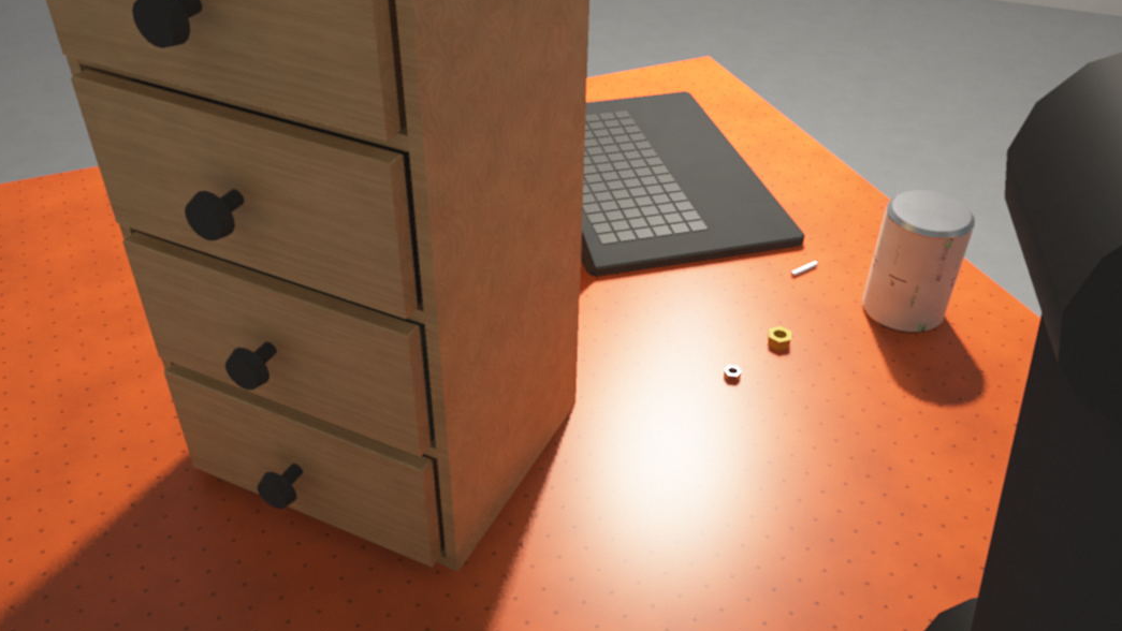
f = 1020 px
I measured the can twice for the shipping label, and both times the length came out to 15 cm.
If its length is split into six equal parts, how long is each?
2.5 cm
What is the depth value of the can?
103.3 cm
